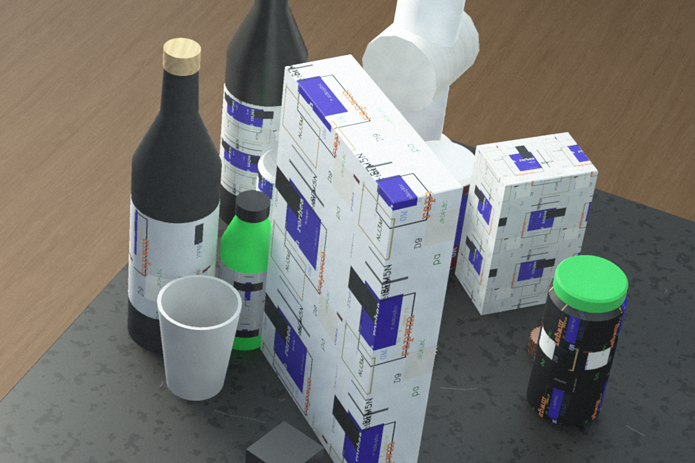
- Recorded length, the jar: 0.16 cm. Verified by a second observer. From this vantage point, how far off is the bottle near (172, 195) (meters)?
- roughly 1.51 m
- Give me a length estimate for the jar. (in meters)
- Roughly 0.16 m. The 0.16 cm figure must have the wrong number or unit.
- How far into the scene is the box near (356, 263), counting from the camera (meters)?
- roughly 1.41 m
